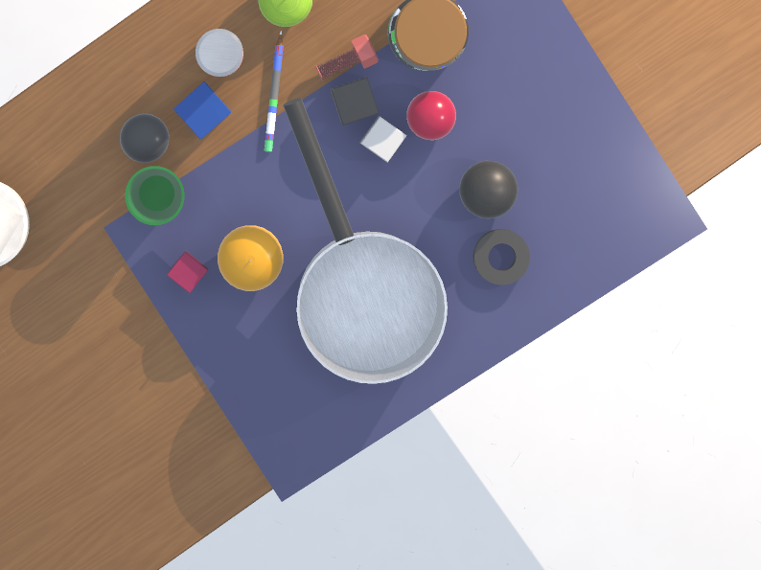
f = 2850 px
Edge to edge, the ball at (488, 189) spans 0.07 meters.
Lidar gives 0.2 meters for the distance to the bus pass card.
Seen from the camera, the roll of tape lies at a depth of 3.28 meters.
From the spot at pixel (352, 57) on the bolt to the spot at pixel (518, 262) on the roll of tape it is 0.3 meters.
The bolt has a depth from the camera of 3.26 meters.
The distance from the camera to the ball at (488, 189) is 3.23 meters.
